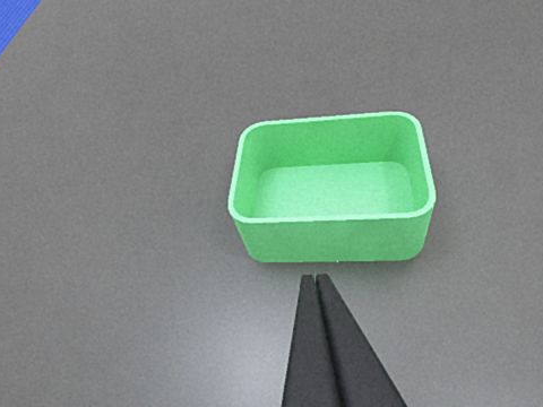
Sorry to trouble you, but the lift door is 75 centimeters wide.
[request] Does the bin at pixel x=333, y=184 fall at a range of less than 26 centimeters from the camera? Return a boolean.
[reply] false
